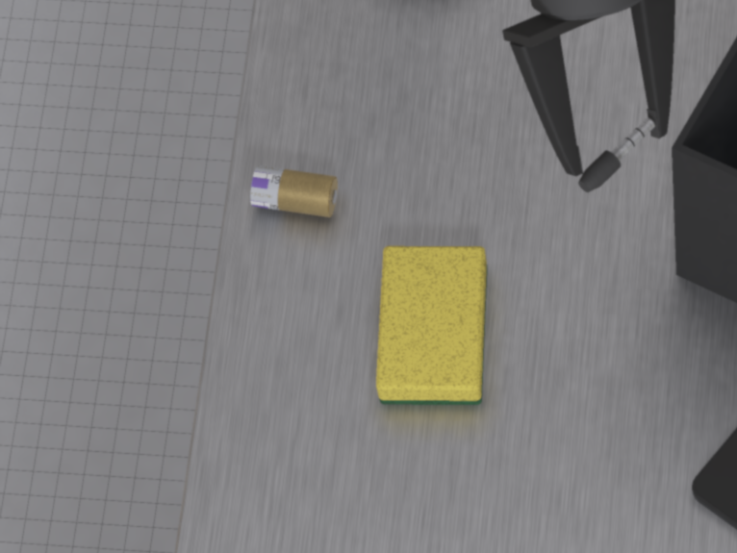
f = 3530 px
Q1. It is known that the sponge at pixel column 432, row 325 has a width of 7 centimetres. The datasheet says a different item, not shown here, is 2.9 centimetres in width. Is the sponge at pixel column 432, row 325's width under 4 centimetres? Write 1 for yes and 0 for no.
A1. 0

